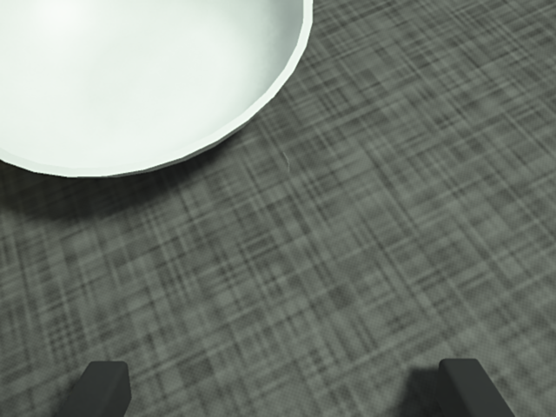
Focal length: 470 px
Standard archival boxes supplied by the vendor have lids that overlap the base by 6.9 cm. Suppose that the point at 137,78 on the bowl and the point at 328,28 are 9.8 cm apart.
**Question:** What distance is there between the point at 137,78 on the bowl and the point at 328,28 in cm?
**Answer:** 9.8

